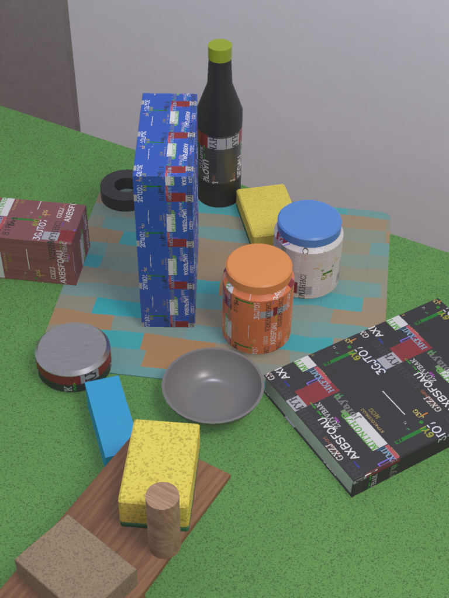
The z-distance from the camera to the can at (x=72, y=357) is 46 inches.
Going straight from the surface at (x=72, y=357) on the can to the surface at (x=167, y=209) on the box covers 7.8 inches.
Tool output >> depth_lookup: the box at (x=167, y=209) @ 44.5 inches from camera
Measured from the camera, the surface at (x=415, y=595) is 39.1 inches away.
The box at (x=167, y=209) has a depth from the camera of 44.5 inches.
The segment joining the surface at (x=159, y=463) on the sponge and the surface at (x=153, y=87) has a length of 38.3 inches.
